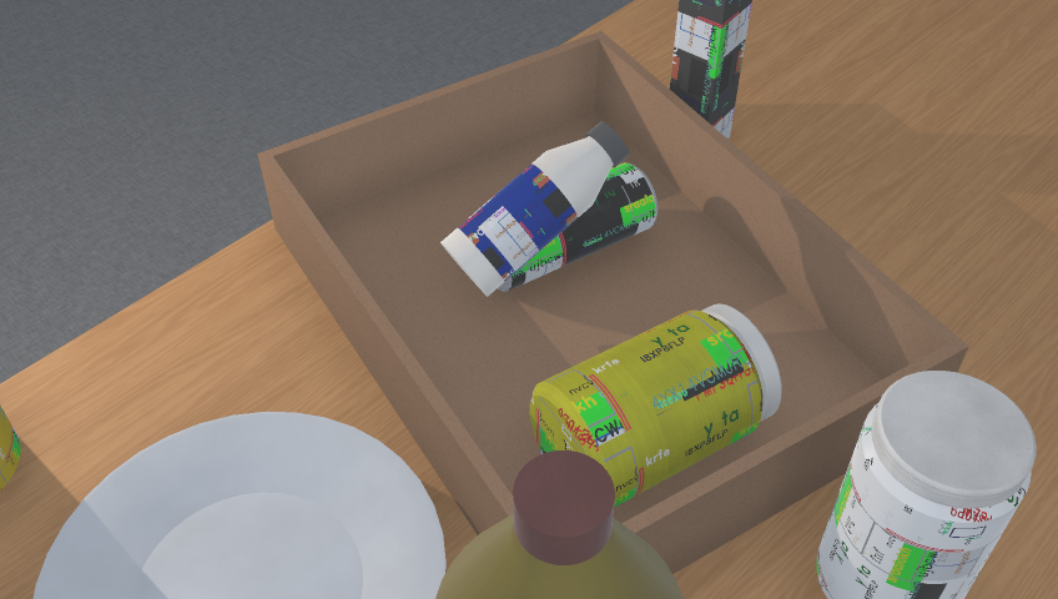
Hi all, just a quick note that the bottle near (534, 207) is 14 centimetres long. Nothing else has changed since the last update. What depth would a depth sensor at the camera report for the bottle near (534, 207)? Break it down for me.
Actual size ≈ 14.0 cm, as given
Edges: (463, 270), (618, 135)
Size in pixels = √((618 − 463)² + (270 − 135)²) = 206 px
Focal length ≈ 1100 px
Depth = focal length × actual size / size in pixels = 1100 × 14.0 / 206 = 74.8 cm
